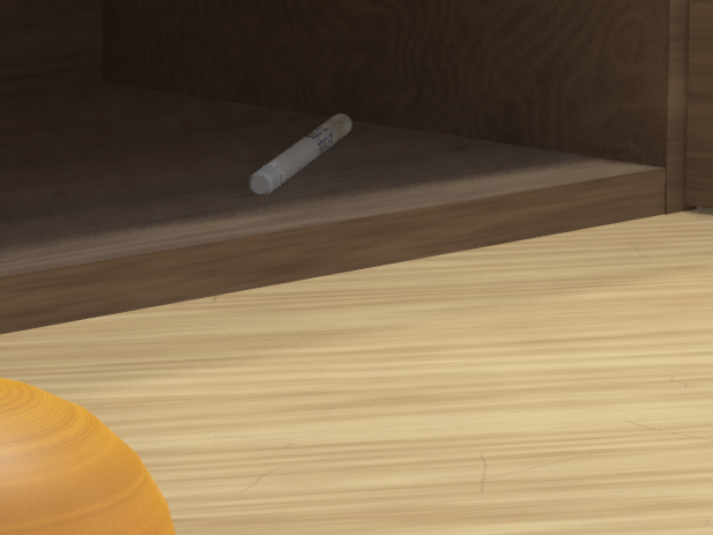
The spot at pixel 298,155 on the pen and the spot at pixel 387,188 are 3.8cm apart.
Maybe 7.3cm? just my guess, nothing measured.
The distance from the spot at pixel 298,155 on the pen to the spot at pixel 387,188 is 3.8cm.
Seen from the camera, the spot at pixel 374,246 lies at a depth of 75.5cm.
